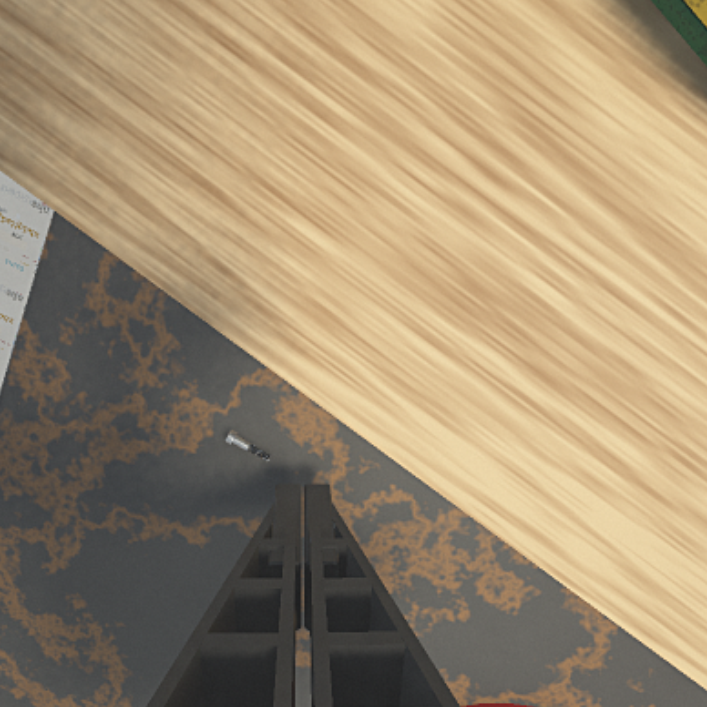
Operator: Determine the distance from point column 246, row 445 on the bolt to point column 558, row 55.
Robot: 14.4 centimetres.
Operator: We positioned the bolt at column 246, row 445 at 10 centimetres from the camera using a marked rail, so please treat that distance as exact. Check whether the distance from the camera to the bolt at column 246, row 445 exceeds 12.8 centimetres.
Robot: No.
